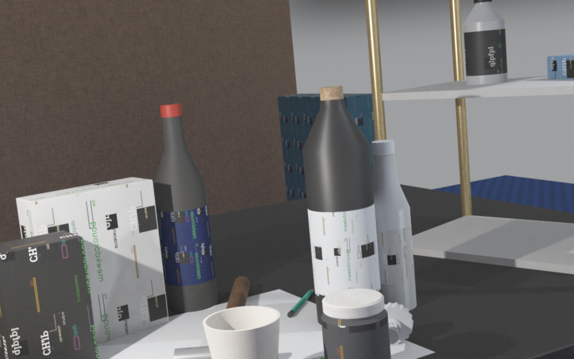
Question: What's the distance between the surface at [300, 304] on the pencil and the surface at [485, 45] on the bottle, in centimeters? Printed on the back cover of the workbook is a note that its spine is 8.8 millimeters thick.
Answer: approximately 54.9 centimetres

